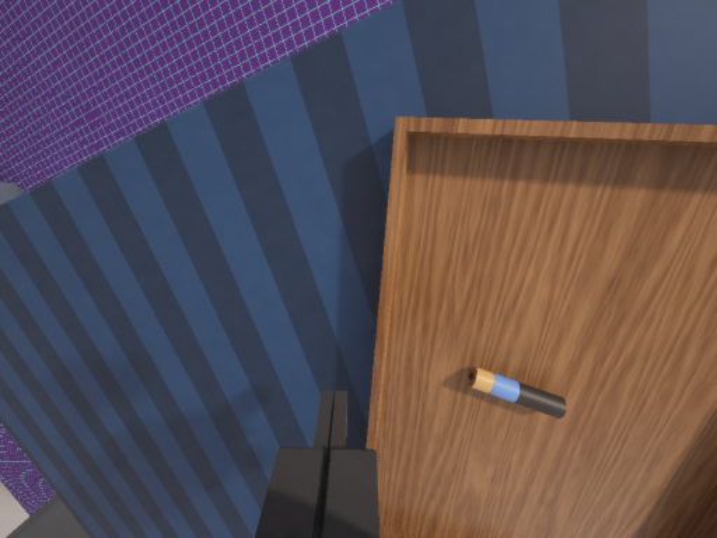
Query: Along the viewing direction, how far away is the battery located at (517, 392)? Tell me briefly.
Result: It's roughly 5.6 inches from the lens.
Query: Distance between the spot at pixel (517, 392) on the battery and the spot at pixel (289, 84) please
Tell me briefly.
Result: Roughly 7.2 inches in a straight line.
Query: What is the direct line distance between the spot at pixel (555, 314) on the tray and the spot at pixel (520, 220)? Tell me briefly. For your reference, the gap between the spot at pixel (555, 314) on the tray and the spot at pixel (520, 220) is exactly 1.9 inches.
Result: Using the given value, 1.9 inches.
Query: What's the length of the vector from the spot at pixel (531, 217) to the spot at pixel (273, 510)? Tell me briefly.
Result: It comes to 5.5 inches.
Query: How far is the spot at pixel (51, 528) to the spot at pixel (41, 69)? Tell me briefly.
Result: I get 90.2 inches.
